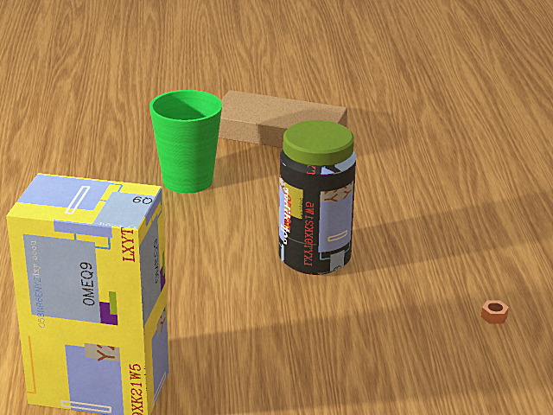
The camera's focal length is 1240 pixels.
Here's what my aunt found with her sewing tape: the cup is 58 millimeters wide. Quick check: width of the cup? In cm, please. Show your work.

Physical size ~ 5.8 cm, as given
No estimate is needed, so the answer is 5.8 cm.
